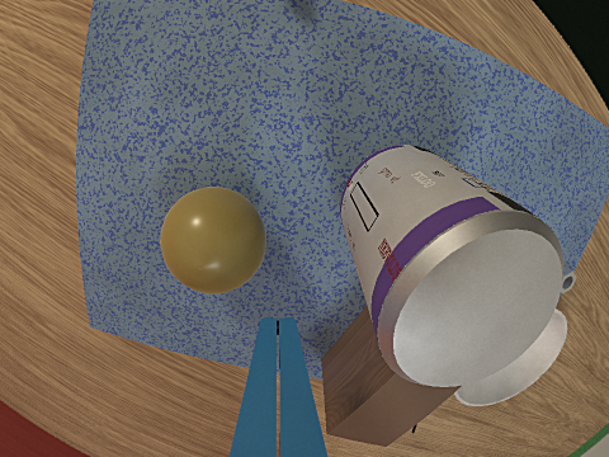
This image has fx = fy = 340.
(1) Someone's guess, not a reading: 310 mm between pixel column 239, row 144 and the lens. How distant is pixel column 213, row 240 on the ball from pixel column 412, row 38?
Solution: roughly 149 mm
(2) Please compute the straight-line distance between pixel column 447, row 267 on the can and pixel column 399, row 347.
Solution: About 31 mm apart.
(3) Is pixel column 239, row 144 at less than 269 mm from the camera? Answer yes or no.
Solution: Yes
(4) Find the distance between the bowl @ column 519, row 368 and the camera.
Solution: 260 mm.
